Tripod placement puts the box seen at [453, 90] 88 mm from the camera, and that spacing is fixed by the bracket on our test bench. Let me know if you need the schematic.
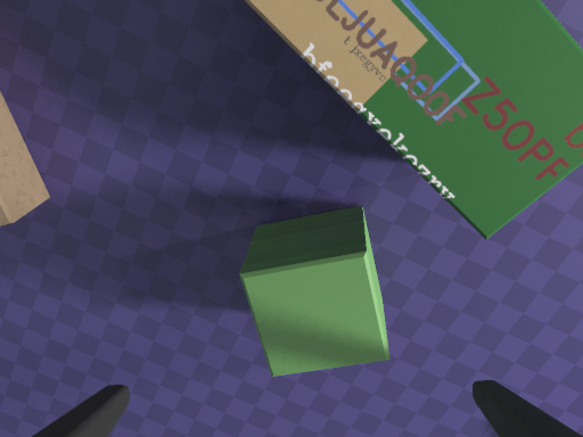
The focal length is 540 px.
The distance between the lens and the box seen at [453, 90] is 88 mm.
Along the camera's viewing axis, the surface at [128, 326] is 167 mm out.
